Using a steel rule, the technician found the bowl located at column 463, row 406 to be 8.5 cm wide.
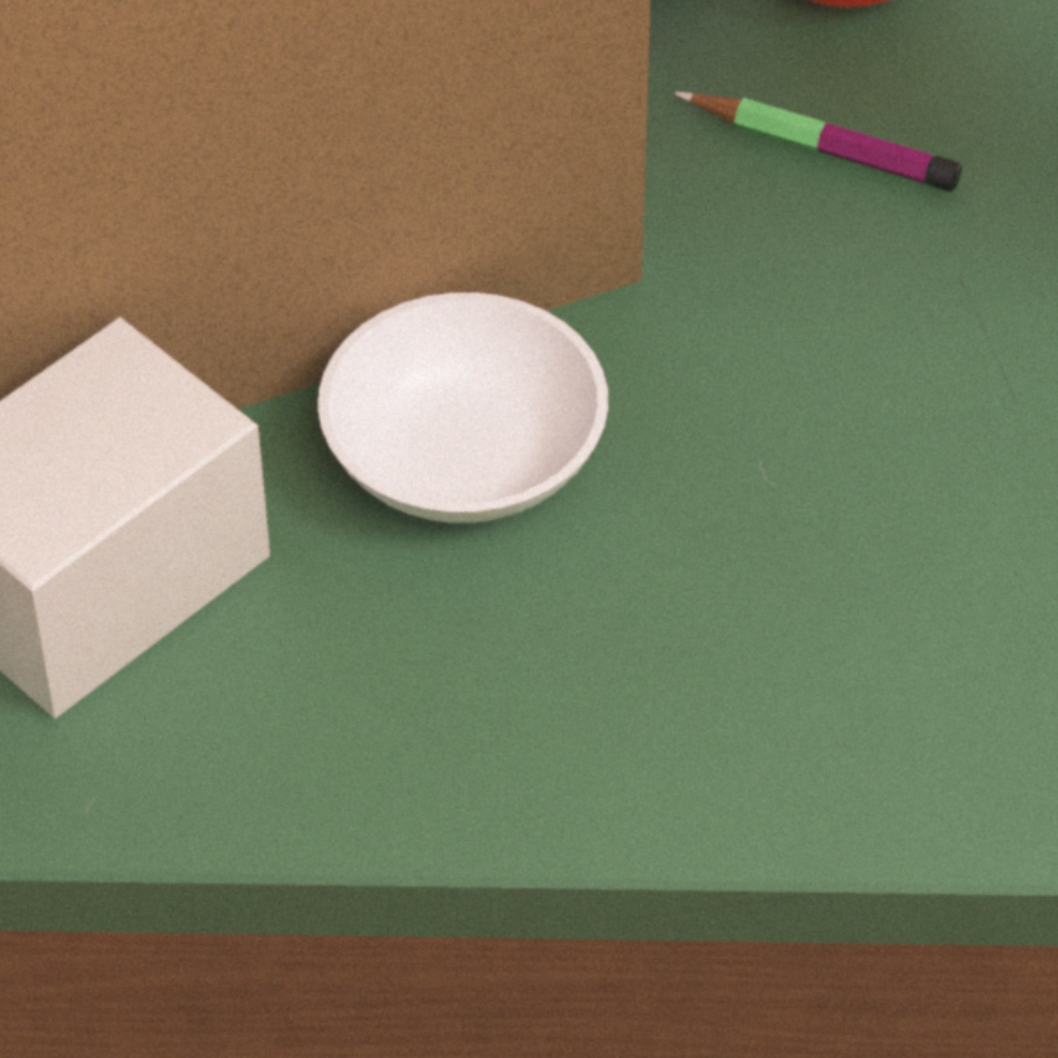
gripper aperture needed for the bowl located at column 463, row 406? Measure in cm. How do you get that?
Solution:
True size = 8.5 cm (as stated)
So the width is 8.5 cm.
